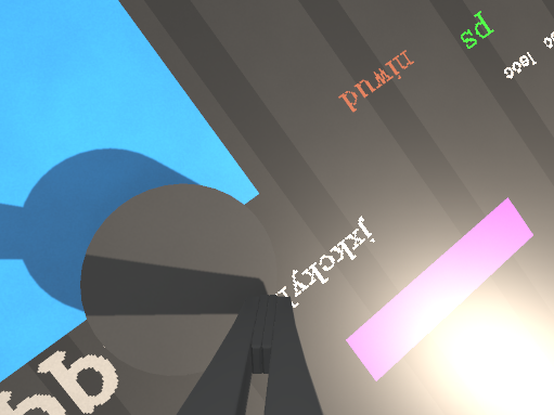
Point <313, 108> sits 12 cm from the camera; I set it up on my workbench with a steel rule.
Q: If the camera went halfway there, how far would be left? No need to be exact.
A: That comes to 6 cm.
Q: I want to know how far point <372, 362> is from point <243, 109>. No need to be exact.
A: It comes to 9 cm.
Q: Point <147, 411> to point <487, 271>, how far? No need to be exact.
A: I get 12 cm.
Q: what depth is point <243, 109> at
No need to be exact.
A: 12 cm from the camera.
